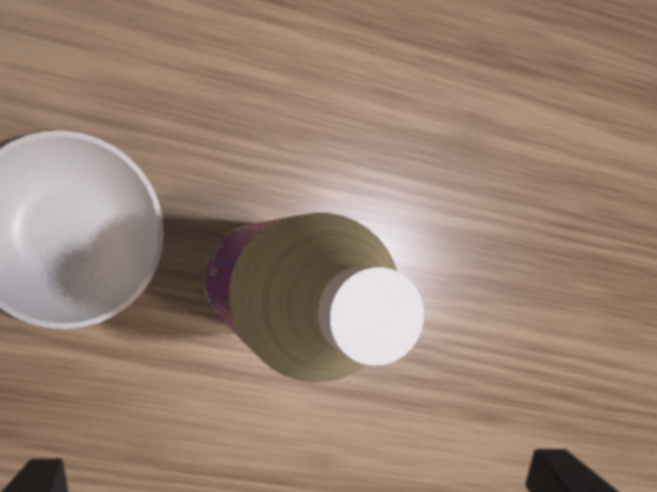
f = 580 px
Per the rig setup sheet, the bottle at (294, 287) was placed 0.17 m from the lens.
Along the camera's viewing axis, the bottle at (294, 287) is 0.17 m out.
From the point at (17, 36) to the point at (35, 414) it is 0.185 m.
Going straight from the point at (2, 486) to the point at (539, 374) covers 0.301 m.
